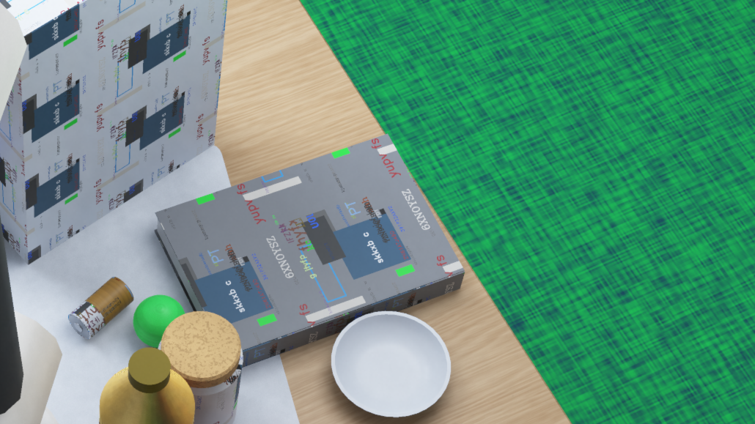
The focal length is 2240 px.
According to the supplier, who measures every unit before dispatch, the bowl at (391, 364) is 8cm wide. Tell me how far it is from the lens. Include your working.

True span ≈ 8.0 cm, as given
Edge pixels: (331, 364), (450, 364)
Span in the image = 450 - 331 = 119 px
Depth = focal length · true span / span in the image = 2240 · 8.0 / 119 = 150.6 cm
